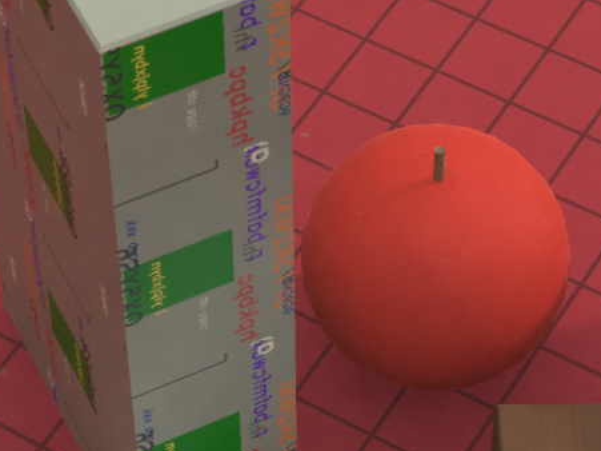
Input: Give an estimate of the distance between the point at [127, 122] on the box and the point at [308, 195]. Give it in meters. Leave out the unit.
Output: 0.2
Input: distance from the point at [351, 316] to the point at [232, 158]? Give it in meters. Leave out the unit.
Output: 0.112
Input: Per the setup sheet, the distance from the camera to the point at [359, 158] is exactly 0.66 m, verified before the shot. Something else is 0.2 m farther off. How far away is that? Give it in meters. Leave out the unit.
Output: 0.86
